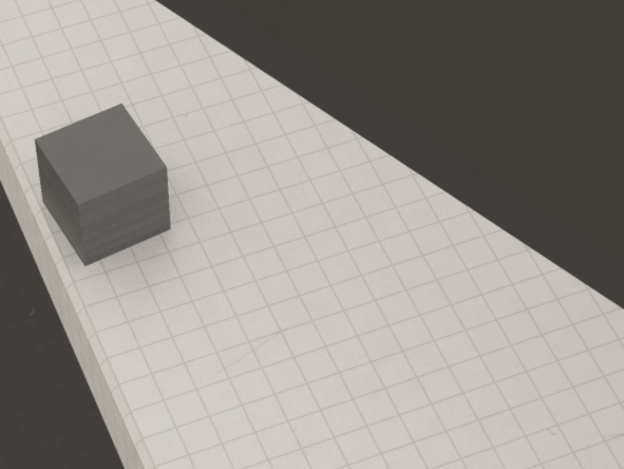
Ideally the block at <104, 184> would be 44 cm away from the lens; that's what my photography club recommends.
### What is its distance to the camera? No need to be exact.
Approx. 55 cm

